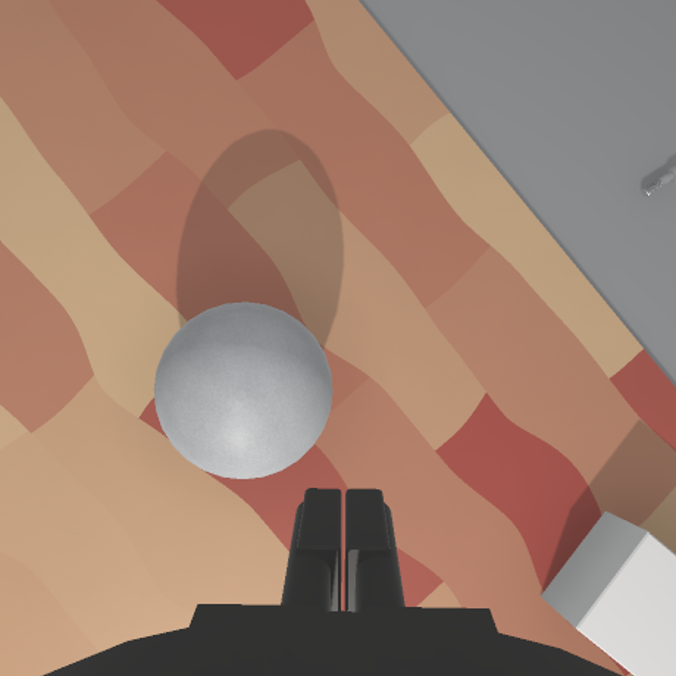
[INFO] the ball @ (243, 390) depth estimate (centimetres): 20
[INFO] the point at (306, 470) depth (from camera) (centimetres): 27
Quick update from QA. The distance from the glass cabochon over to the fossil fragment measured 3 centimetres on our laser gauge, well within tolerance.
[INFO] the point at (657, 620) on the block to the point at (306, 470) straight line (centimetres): 16
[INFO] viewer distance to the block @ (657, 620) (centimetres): 25
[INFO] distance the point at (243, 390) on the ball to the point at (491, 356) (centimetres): 13
